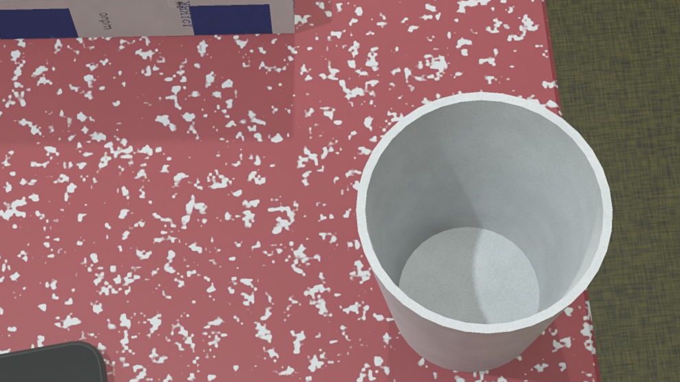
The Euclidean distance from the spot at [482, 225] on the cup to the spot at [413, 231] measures 0.03 m.
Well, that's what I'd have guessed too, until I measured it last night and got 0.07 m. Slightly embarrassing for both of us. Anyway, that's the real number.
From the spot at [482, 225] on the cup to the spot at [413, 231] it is 0.07 m.
